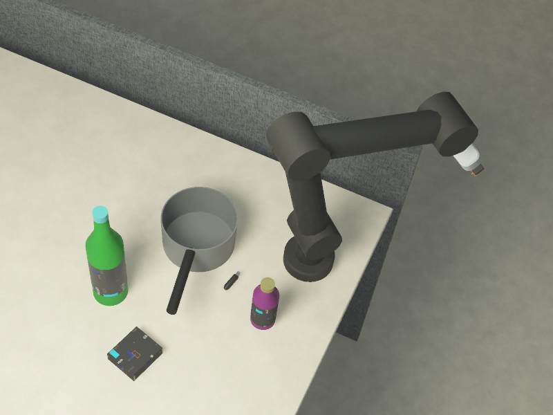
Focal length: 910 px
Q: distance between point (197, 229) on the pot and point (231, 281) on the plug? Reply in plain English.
About 16 centimeters apart.
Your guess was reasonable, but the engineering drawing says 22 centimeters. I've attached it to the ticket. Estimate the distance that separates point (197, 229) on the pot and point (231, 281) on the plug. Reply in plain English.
22 centimeters, going by the figure you gave.
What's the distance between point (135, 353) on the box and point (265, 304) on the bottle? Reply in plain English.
Straight line: 39 centimeters.
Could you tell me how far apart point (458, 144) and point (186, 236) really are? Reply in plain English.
Straight line: 91 centimeters.
